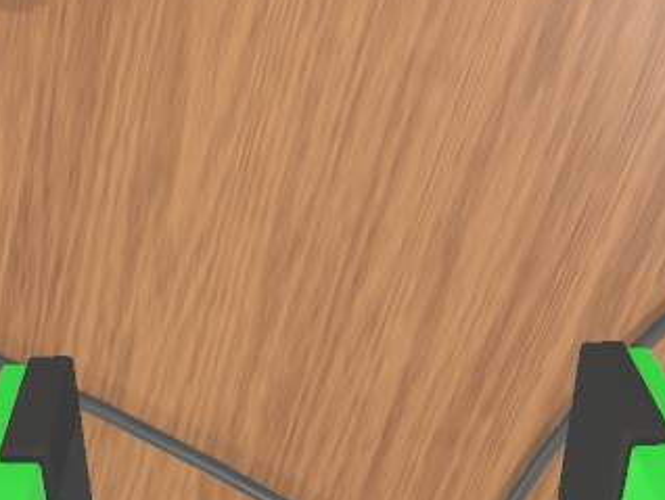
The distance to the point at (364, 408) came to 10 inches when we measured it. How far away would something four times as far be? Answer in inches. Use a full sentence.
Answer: That would be 40 inches.
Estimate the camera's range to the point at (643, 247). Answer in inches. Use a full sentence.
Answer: The scene depth at the point at (643, 247) is 9.3 inches.
